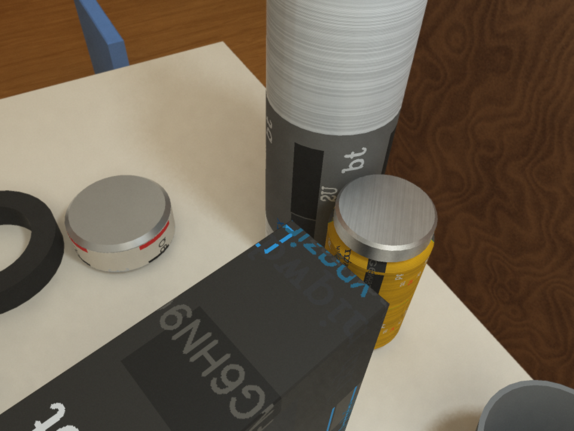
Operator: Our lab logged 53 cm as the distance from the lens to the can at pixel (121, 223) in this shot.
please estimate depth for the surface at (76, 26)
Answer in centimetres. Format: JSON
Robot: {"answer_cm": 285.1}
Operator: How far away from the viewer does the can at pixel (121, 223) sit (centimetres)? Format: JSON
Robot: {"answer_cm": 53}
